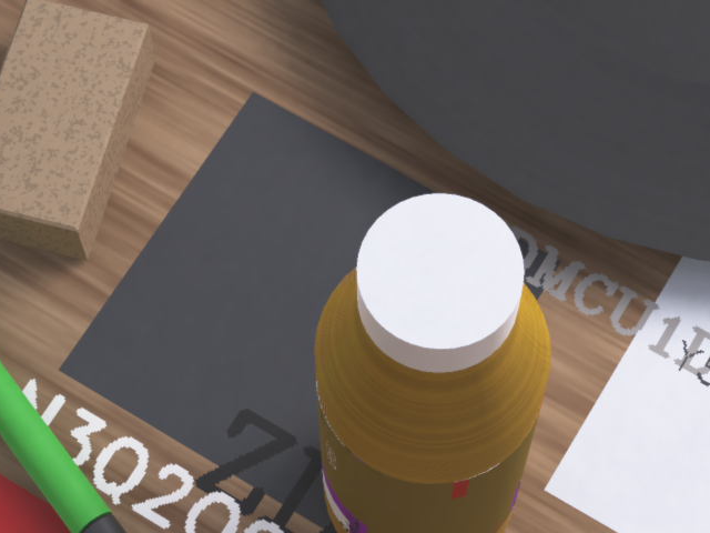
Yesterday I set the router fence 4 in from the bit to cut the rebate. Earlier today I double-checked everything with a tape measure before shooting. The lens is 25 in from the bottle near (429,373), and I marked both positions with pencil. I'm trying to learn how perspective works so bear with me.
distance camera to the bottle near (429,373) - 25 in
